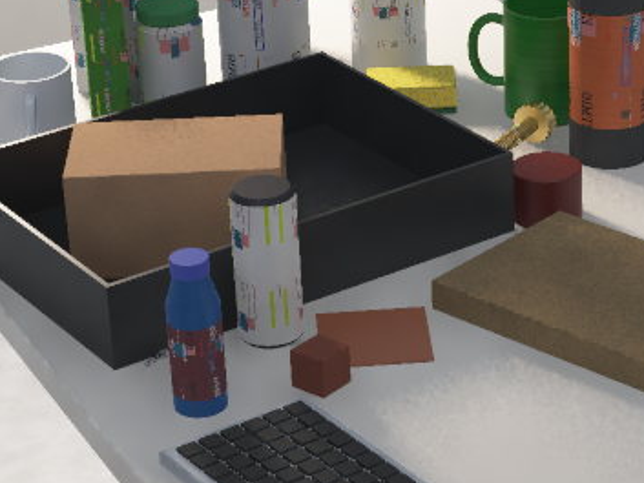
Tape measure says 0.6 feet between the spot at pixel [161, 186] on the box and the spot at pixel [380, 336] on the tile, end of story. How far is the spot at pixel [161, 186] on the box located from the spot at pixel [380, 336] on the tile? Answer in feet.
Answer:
It's 0.6 feet.
